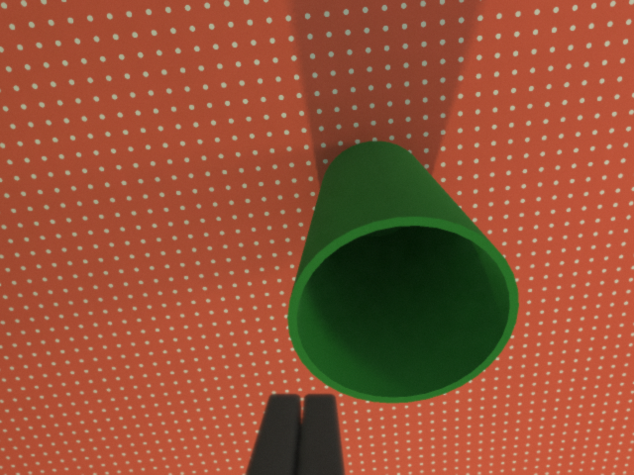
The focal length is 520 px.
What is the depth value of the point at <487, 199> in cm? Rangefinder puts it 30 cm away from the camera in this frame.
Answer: 30
